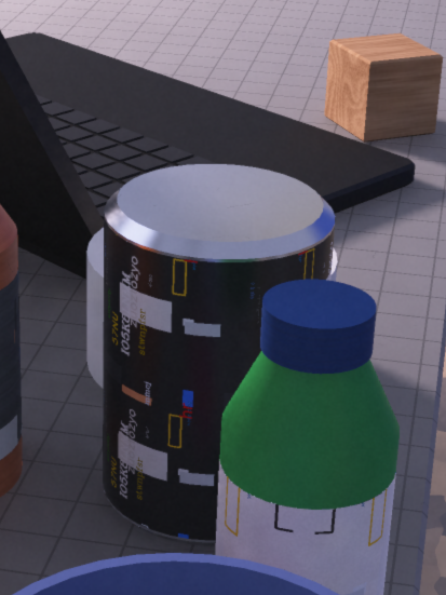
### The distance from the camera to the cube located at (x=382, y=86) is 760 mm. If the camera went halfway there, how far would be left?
380 mm.

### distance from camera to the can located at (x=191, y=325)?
417 mm.

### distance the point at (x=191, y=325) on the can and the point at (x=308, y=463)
76 mm.

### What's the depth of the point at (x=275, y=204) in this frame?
435 mm.

